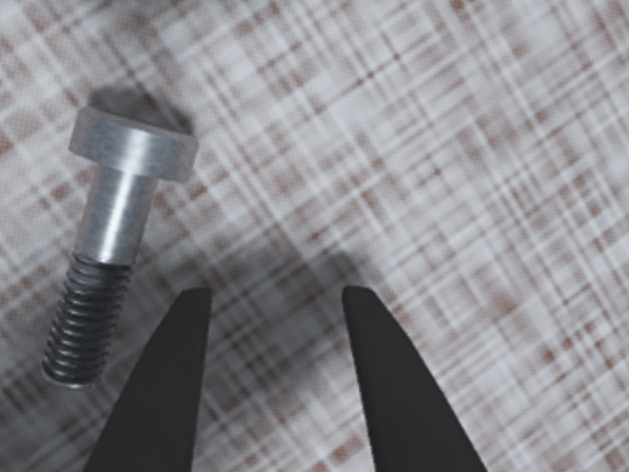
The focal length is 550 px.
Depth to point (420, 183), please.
Approx. 16.7 cm.

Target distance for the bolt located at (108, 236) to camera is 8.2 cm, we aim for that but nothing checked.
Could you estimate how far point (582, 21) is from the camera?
Approx. 16.7 cm.

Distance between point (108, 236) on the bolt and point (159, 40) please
Approx. 5.5 cm.

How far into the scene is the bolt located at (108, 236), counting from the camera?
Approx. 12.6 cm.

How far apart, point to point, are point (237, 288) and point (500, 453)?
Approx. 10.3 cm.

